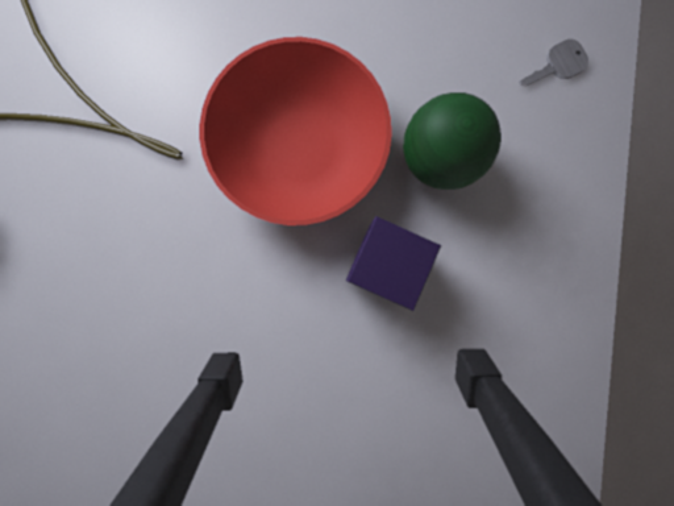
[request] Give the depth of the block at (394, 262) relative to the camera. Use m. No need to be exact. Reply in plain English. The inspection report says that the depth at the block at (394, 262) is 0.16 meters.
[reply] It's 0.16 meters away.
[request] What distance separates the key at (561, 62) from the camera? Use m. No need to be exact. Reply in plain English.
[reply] It's 0.2 meters away.
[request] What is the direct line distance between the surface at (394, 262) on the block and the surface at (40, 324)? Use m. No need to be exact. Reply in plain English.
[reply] I get 0.2 meters.
